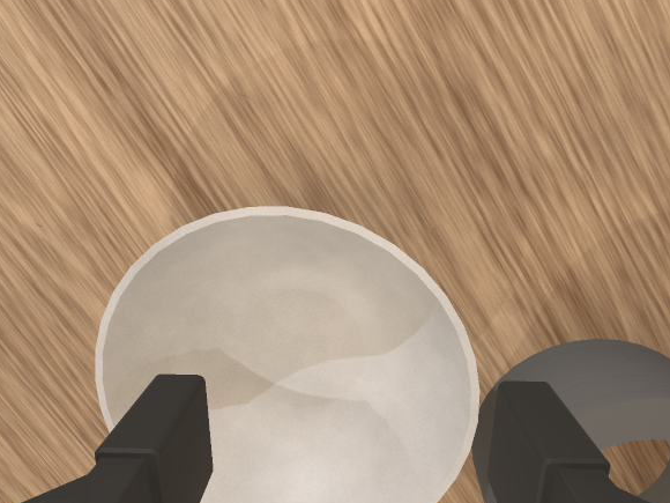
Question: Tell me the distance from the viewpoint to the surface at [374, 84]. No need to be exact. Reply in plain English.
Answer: Estimated at 18 centimetres.

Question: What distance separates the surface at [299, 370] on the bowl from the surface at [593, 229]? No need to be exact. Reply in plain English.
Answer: That's roughly 14 centimetres.

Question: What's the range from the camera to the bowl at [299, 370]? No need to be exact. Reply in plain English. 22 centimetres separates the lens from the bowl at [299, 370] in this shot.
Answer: It's 22 centimetres away.

